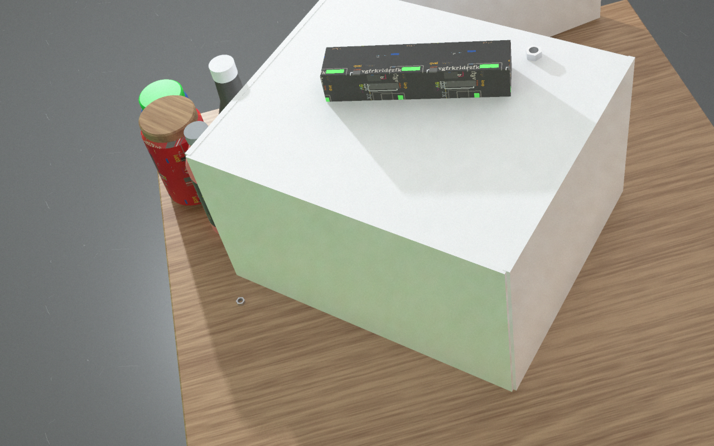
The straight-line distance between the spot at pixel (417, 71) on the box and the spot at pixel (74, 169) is 1553mm.
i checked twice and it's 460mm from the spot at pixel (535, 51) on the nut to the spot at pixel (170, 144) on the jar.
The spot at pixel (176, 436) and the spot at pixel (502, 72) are 1134mm apart.
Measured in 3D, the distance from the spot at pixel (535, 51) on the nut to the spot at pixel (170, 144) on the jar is 460mm.
